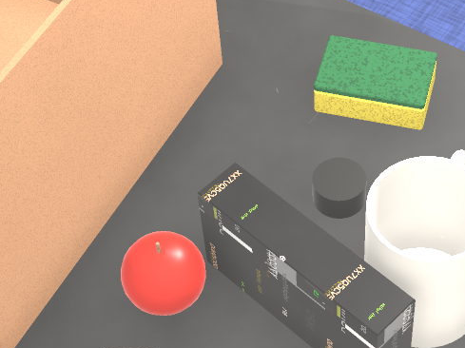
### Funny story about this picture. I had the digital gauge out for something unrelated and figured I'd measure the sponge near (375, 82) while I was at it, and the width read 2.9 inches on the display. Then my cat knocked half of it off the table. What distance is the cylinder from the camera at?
43 inches

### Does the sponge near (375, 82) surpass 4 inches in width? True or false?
false

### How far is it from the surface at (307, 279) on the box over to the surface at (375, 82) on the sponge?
10.4 inches

